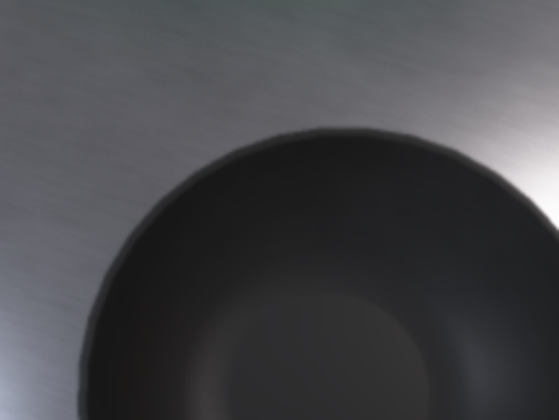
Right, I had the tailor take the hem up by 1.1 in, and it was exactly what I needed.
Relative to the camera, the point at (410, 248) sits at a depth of 10.7 in.
